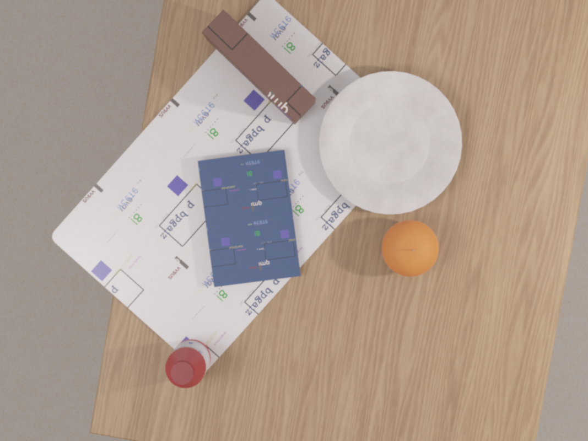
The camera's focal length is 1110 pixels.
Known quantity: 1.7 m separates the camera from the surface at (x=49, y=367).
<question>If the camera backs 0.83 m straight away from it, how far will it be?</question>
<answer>2.53 m</answer>
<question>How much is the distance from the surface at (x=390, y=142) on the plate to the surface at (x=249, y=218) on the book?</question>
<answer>0.17 m</answer>
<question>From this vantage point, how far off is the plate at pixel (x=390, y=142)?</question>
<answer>1.19 m</answer>
